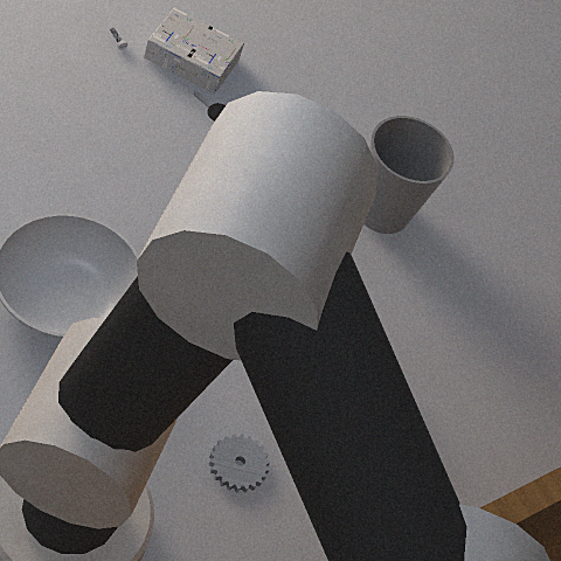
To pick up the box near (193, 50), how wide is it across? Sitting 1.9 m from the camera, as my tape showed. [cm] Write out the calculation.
Distance = 190.0 cm (given)
Opposite edges: (155, 30), (231, 70)
Size in the image = sqrt((231 - 155)^2 + (70 - 30)^2) = 86 px
Focal length: about 1310 px
Physical size = distance * size in the image / focal length = 190.0 * 86 / 1310 = 12.5 cm
